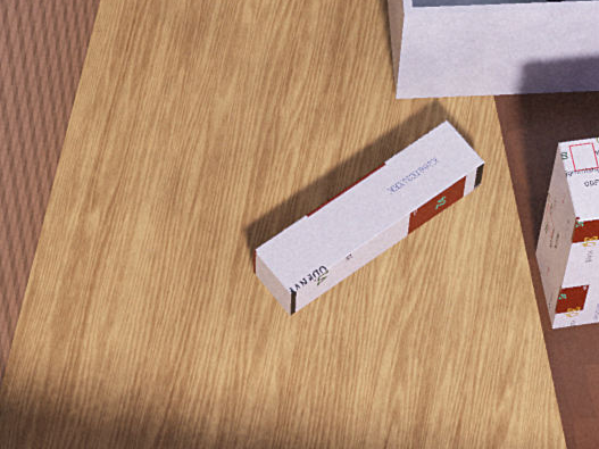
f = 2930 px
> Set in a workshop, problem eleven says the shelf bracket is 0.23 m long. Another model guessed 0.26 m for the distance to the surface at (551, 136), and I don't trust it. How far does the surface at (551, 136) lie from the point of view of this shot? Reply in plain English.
About 2.16 m from the camera.
